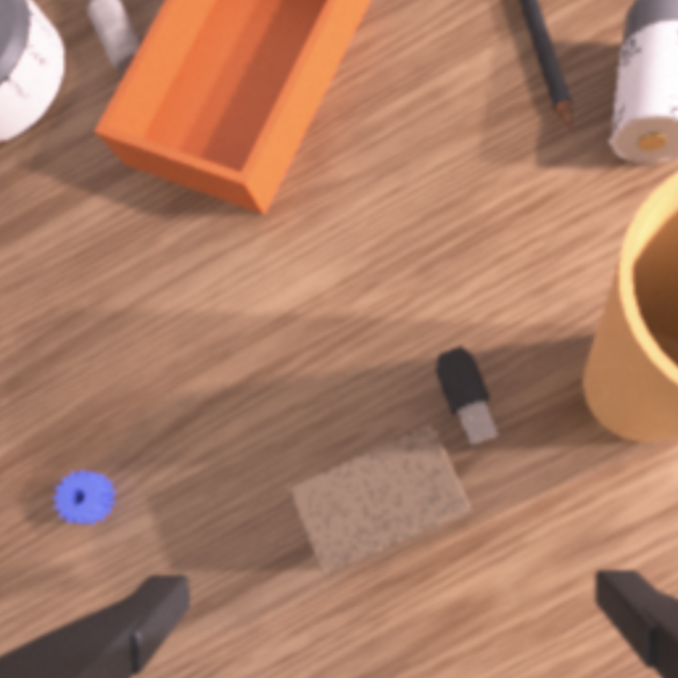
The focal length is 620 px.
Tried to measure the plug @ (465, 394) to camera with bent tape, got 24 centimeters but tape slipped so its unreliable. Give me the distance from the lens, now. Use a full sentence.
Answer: The camera sees the plug @ (465, 394) at a depth of 25 centimeters.
